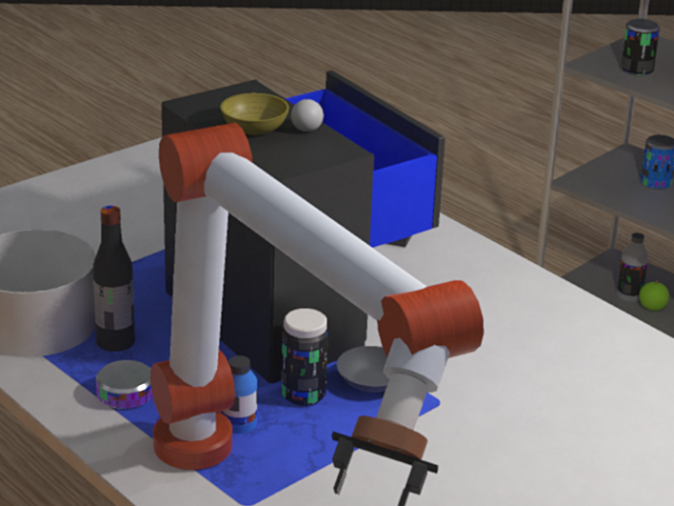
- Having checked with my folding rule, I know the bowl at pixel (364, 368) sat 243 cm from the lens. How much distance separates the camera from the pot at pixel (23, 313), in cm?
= 240
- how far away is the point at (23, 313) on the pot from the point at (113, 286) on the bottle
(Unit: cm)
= 14
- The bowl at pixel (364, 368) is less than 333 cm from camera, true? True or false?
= True.
